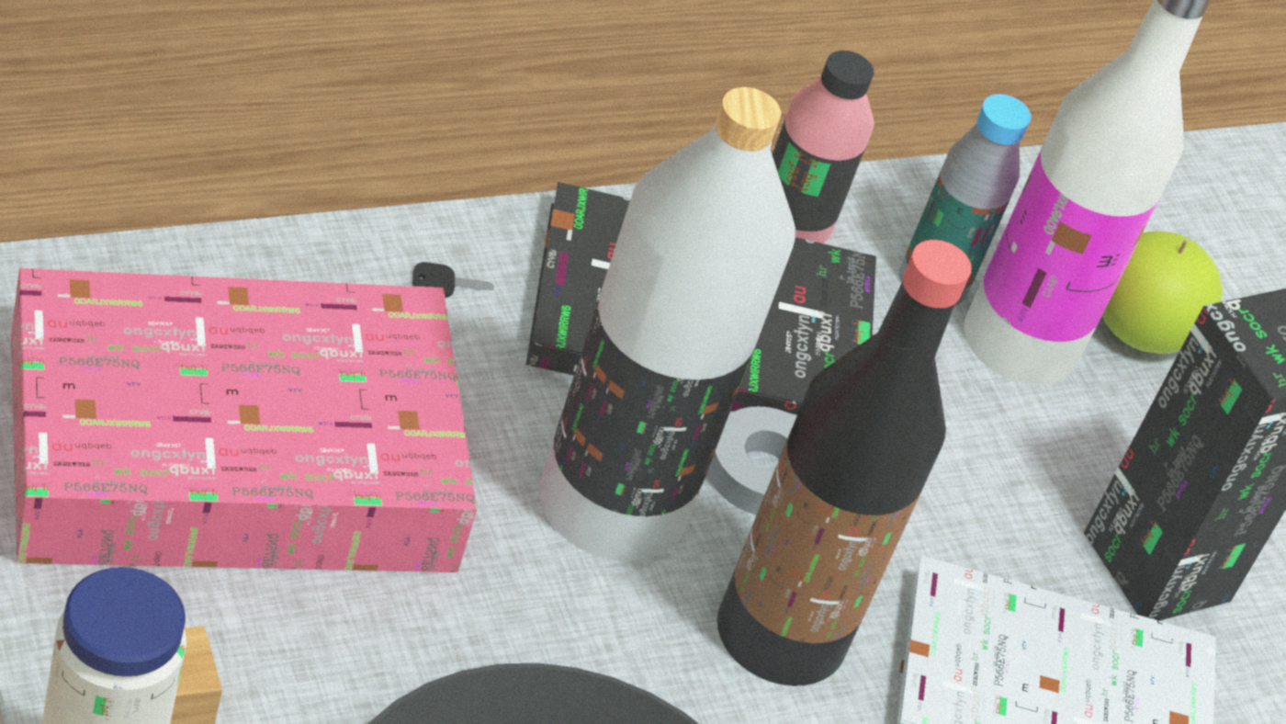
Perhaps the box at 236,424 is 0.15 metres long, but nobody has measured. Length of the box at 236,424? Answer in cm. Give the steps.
Distance from the camera ~ 166.7 cm
Endpoints: (13, 415), (463, 425)
Apparent size = sqrt((463 - 13)**2 + (425 - 415)**2) = 450 px
Focal length ~ 3070 px
Actual size = distance from the camera * apparent size / focal length = 166.7 * 450 / 3070 = 24.4 cm
